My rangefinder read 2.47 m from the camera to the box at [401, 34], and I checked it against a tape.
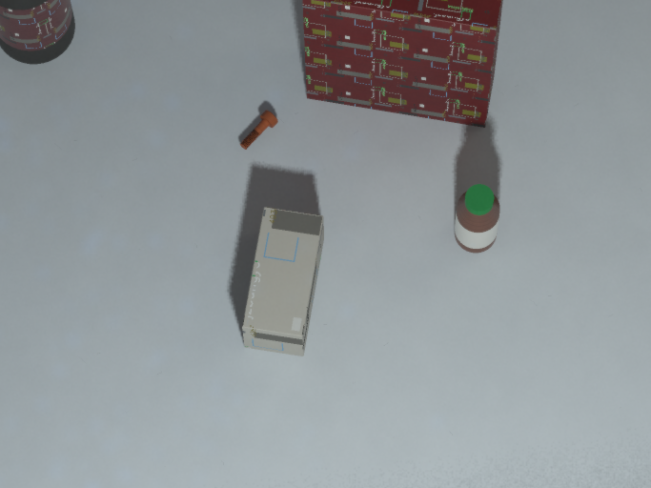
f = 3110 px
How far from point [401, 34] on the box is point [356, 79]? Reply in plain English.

A string stretched from point [401, 34] on the box to point [356, 79] would measure 0.12 m.

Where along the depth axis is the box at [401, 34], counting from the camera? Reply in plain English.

Seen from the camera, the box at [401, 34] lies at a depth of 2.47 m.

